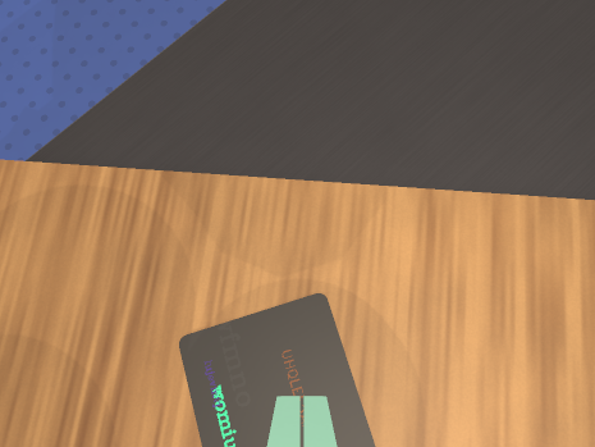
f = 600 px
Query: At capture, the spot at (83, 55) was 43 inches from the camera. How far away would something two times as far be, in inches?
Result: 86 inches
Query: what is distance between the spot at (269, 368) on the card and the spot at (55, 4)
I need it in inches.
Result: Around 44.8 inches
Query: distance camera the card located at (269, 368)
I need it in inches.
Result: Around 7.9 inches
